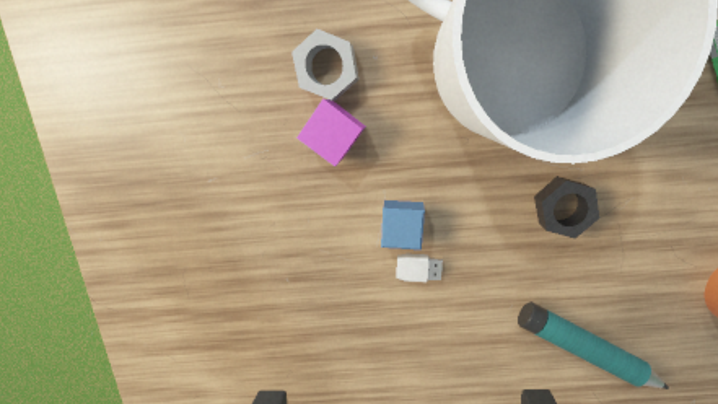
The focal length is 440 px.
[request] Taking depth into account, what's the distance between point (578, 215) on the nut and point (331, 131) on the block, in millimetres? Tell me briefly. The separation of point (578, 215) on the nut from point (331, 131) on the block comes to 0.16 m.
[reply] Straight-line distance, point (578, 215) on the nut to point (331, 131) on the block: 160 millimetres.
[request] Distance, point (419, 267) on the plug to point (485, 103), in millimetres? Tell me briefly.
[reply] Point (419, 267) on the plug and point (485, 103) are 110 millimetres apart.
